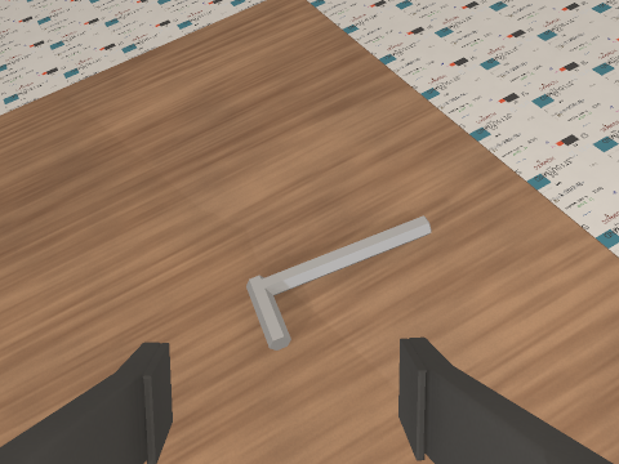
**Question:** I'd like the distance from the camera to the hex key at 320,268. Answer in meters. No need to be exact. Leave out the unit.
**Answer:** 0.26

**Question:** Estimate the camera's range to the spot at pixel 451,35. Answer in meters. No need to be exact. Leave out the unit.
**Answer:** 1.7

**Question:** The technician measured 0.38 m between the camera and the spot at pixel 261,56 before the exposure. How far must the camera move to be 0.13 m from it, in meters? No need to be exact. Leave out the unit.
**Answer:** 0.25

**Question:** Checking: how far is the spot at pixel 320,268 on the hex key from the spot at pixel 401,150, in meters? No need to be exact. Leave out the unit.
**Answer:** 0.09

